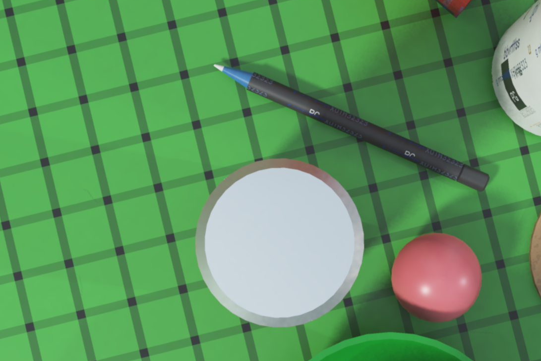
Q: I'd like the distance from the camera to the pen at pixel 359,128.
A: The distance from the camera to the pen at pixel 359,128 is 53.1 centimeters.
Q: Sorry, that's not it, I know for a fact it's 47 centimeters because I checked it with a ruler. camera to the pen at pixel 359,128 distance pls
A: The z-distance from the camera to the pen at pixel 359,128 is 47 centimeters.
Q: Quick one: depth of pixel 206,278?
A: The z-distance from the camera to pixel 206,278 is 37 centimeters.
